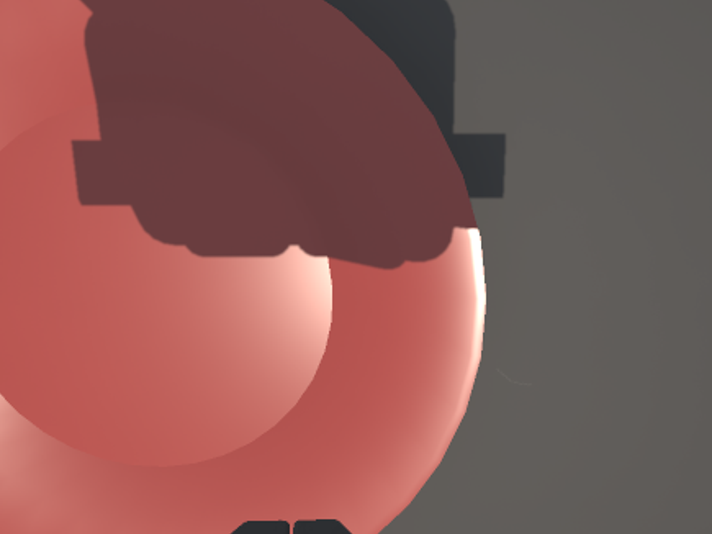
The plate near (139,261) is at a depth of 0.214 m.
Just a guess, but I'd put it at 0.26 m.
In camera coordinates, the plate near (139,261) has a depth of 0.214 m.
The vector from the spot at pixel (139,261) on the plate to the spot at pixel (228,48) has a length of 0.065 m.
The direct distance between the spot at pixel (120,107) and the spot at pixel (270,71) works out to 0.043 m.
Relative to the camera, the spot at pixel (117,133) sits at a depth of 0.204 m.
